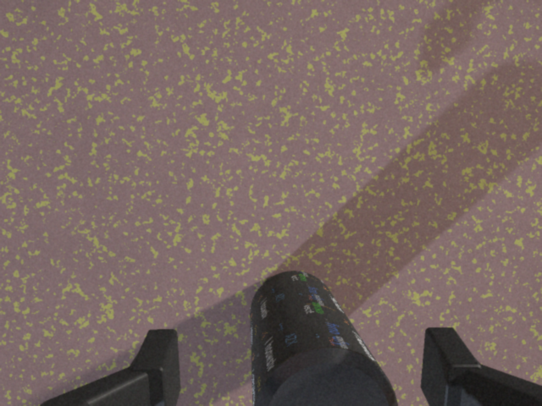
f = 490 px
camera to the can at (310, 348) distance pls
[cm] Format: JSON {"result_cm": 17.6}
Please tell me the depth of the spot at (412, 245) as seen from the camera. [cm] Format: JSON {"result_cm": 30.8}
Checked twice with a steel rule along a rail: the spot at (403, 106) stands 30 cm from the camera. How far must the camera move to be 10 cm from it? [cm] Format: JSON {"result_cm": 20}
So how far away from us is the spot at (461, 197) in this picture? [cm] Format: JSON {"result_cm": 30.7}
